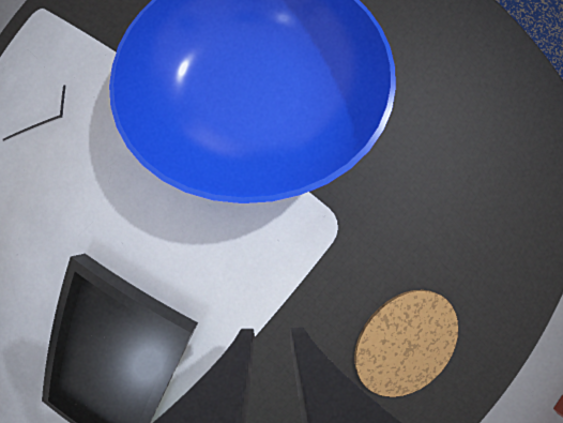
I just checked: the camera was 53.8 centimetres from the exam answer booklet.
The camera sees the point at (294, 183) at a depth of 15.3 centimetres.
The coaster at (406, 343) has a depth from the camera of 18.8 centimetres.
